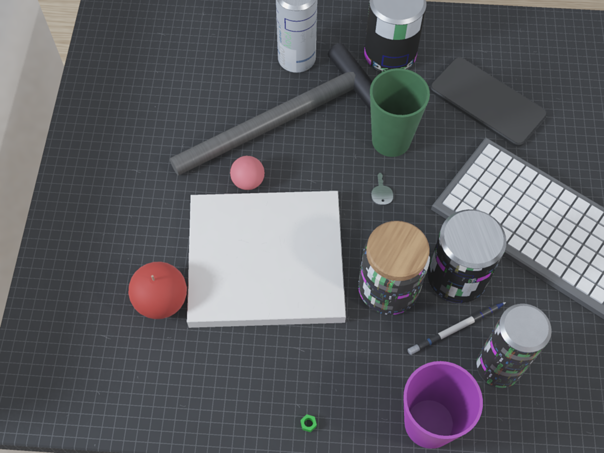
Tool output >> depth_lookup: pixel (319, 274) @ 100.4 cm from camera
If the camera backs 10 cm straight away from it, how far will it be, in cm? 110.4 cm.
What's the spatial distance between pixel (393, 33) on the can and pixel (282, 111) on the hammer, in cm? 17.8 cm.
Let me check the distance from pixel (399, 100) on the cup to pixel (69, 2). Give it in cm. 130.3 cm.
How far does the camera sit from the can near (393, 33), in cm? 108.8 cm.
